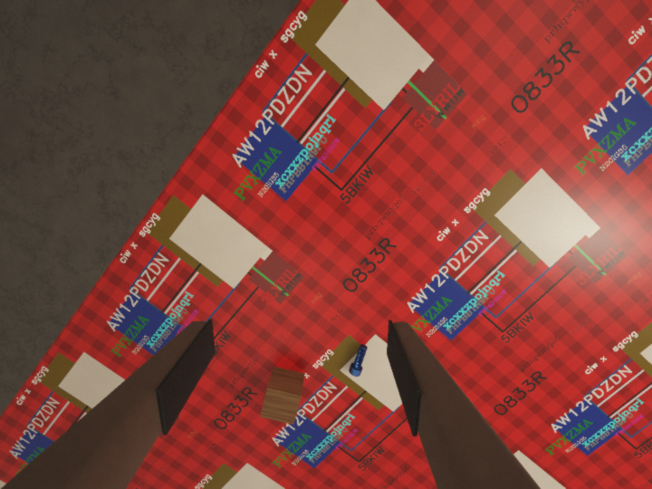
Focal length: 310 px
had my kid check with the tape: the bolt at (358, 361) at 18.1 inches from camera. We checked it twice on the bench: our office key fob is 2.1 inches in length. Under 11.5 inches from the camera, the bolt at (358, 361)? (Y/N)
N
